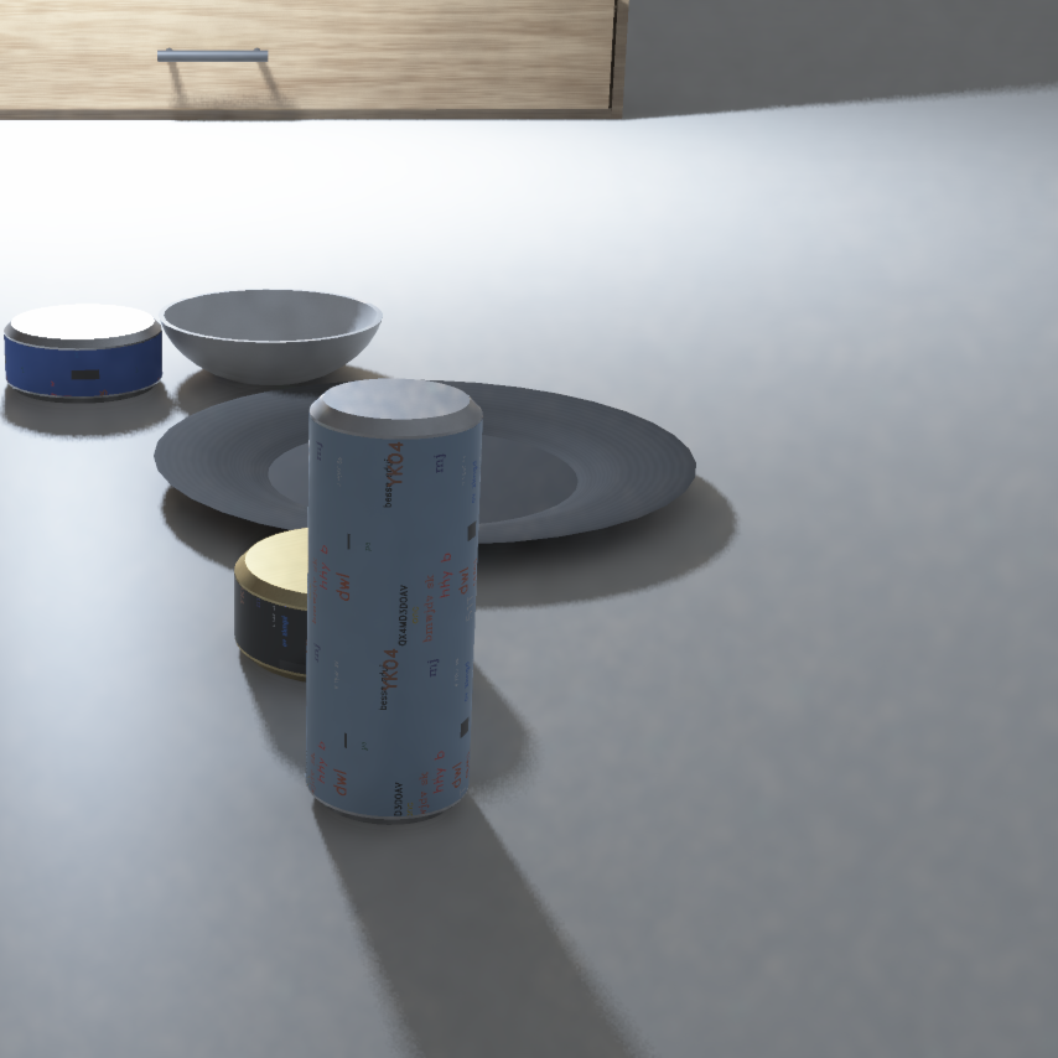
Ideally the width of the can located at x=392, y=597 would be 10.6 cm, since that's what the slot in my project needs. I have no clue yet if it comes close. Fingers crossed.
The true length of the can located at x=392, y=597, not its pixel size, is 14 cm.
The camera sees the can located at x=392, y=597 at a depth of 64.3 cm.
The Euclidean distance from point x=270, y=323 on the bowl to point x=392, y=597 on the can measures 59.5 cm.
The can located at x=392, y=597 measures 5.2 cm across.
